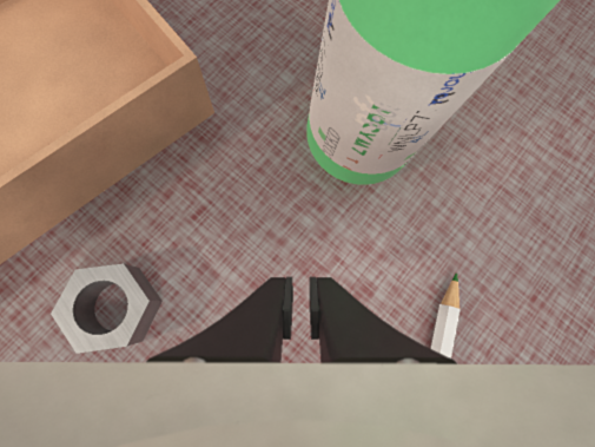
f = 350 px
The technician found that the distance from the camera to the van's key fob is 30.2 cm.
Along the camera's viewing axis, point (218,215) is 16.4 cm out.
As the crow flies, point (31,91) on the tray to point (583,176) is 27.7 cm.
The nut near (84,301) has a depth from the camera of 14.3 cm.
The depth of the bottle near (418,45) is 8.2 cm.
